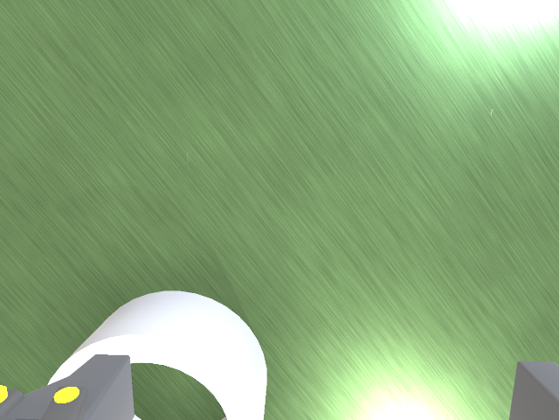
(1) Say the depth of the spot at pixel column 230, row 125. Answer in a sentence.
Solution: It's about 7.9 inches away.
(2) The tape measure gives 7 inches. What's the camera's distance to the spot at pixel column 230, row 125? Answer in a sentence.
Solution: I'll go with the given 7 inches.
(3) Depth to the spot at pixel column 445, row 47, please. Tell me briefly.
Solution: Depth: 6.7 inches.
